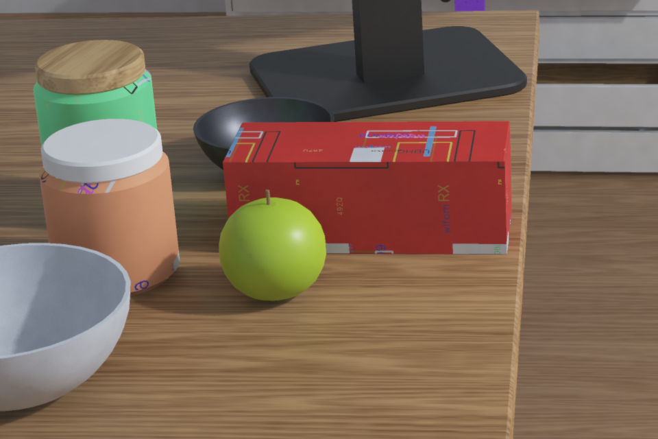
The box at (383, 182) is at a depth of 122.4 centimeters.
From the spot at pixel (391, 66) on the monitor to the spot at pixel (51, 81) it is 36.4 centimeters.
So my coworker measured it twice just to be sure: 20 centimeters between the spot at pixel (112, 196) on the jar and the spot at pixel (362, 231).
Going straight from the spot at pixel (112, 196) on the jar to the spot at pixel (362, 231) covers 20 centimeters.
